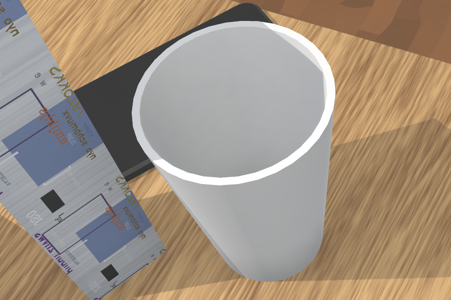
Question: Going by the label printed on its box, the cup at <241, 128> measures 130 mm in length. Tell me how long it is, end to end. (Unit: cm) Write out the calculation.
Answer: Actual span ≈ 13.0 cm, as given
Answer: 13.0 cm
